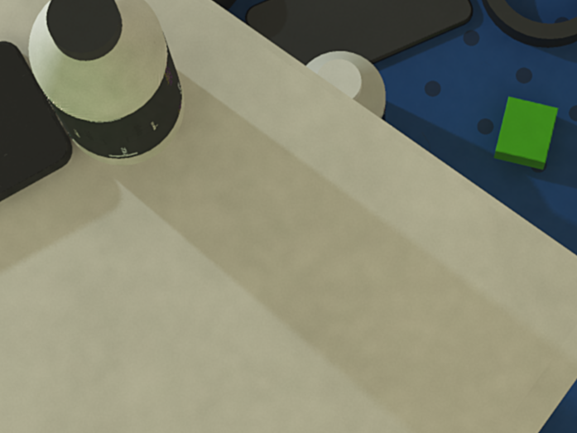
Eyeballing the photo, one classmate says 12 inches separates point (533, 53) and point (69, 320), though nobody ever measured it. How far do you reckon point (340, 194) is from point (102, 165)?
4.5 inches
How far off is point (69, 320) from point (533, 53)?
25.9 inches
